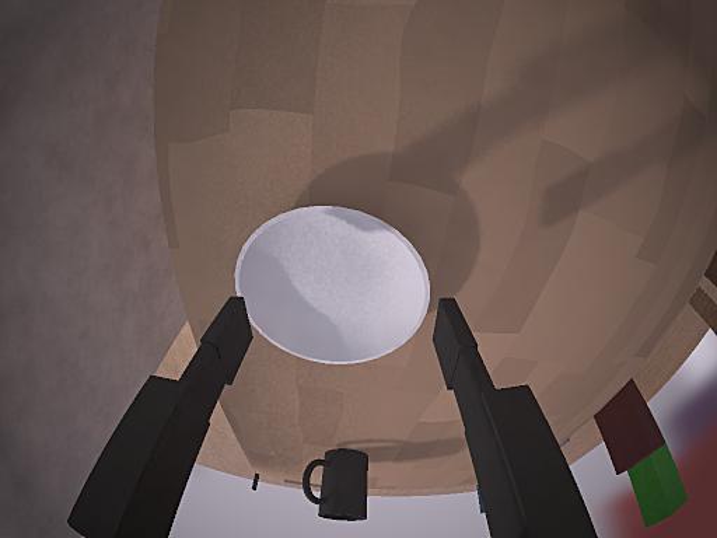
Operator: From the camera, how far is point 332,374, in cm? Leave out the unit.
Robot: 25.5
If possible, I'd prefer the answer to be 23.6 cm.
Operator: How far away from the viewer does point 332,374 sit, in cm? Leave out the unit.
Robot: 25.5
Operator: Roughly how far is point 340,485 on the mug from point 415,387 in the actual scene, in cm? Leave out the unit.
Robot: 19.1
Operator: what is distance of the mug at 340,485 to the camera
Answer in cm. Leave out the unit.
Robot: 30.7
